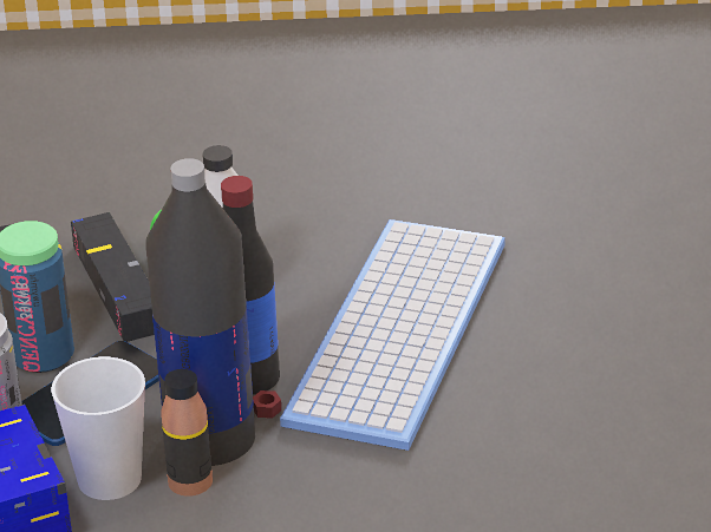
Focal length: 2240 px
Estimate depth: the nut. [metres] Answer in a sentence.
The depth of the nut is 2.21 m.
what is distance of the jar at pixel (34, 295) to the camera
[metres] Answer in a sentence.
Along the camera's viewing axis, the jar at pixel (34, 295) is 2.21 m out.
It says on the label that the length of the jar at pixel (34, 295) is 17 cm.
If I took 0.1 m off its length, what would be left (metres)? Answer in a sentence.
That would be 0.07 m.
